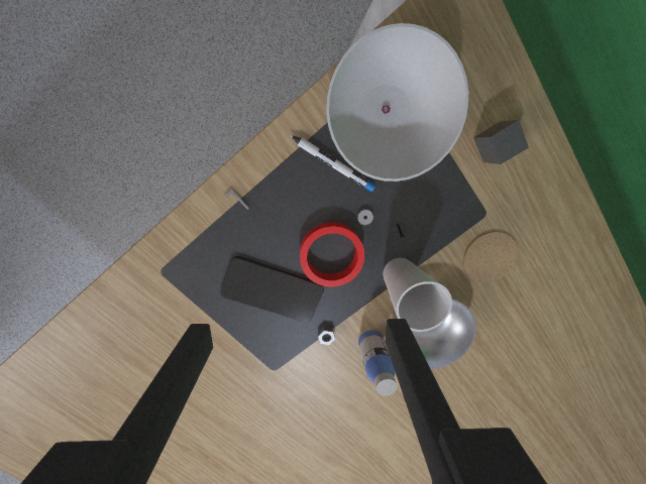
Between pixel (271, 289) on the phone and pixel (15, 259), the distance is 1274 mm.
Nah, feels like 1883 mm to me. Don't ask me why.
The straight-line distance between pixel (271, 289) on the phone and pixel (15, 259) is 1274 mm.
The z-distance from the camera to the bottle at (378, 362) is 437 mm.
